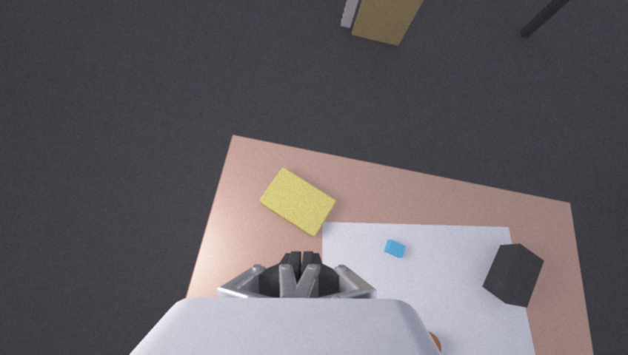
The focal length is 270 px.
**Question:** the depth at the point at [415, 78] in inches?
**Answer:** 67.9 in

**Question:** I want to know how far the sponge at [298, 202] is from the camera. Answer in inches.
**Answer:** 17.7 in

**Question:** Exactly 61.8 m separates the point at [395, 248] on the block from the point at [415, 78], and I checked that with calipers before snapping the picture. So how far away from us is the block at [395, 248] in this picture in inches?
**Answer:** 17.9 in

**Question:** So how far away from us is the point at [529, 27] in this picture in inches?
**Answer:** 74.8 in

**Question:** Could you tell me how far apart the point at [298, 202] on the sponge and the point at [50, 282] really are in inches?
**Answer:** 53.4 in

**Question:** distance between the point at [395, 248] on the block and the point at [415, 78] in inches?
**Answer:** About 61.8 in, going by the photo. Is 61.8 m a typo?

